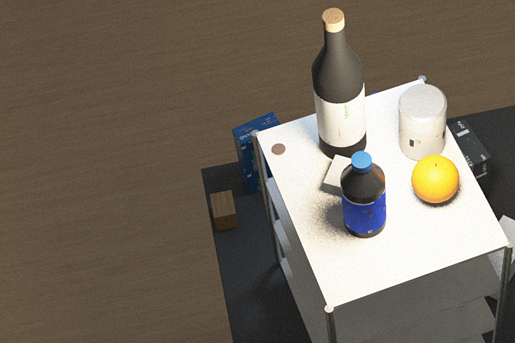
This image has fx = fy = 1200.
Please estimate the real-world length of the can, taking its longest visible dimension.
My estimate is 0.4 ft.
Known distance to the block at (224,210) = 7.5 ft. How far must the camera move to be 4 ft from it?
That would be 3.5 ft.
